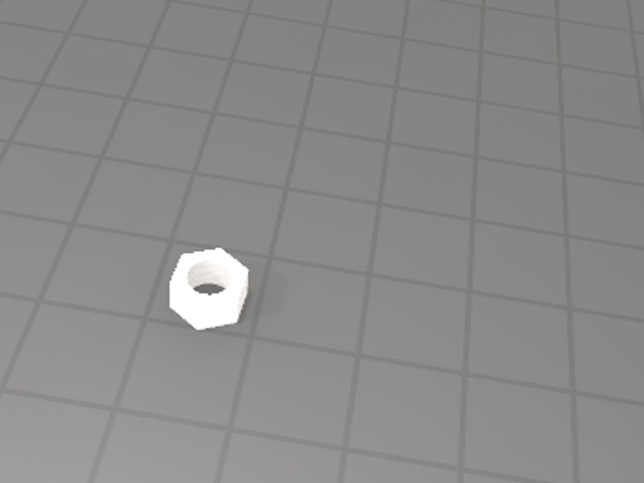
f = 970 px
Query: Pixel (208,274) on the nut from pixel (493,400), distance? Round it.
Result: Somewhere around 3 inches.
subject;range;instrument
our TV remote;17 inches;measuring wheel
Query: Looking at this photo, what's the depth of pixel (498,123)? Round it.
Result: About 13 inches from the camera.
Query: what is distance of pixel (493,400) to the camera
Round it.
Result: Roughly 10 inches.
